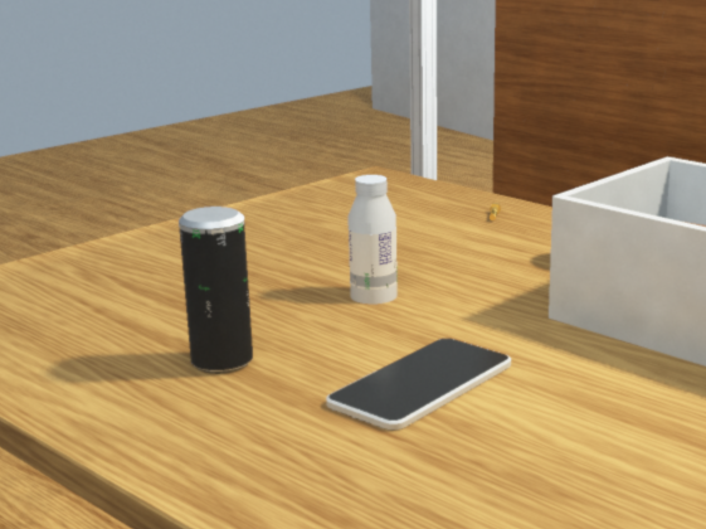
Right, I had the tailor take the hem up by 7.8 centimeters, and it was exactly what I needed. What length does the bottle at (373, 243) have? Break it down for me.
Depth ≈ 111.5 cm
Edge pixels: (371, 175), (373, 302)
Apparent span = √((373 - 371)² + (302 - 175)²) = 127 px
Focal length ≈ 1150 px
Actual span = depth · apparent span / focal length = 111.5 · 127 / 1150 = 12.3 cm
